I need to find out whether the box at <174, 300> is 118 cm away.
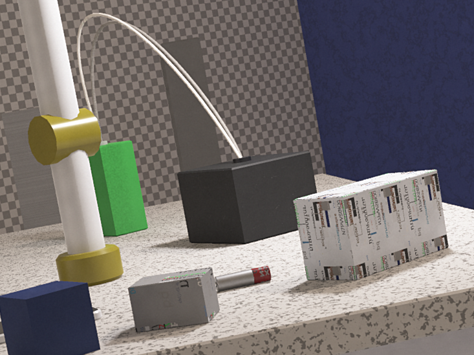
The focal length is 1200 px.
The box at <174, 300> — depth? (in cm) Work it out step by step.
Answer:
True size ≈ 7.1 cm
Edges: (131, 306), (216, 293)
Size in pixels = √((216 - 131)² + (306 - 293)²) = 86 px
Distance from the camera = focal length · true size / size in pixels = 1200 · 7.1 / 86 = 99.1 cm
